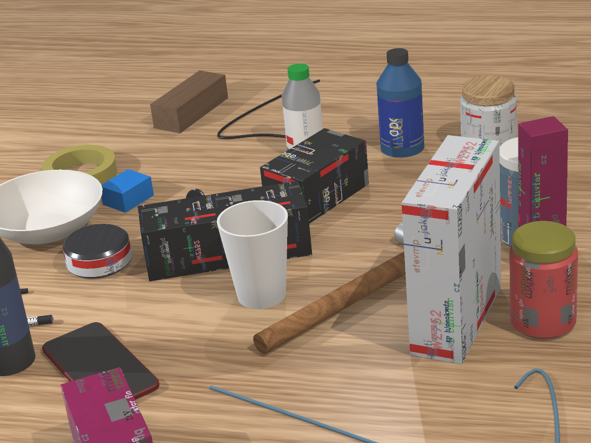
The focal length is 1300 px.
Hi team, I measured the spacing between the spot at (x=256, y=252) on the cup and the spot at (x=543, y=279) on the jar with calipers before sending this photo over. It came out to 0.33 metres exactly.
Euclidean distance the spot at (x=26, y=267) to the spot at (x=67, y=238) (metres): 0.07
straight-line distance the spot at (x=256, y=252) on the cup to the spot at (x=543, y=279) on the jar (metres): 0.33
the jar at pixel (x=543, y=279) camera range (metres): 1.41
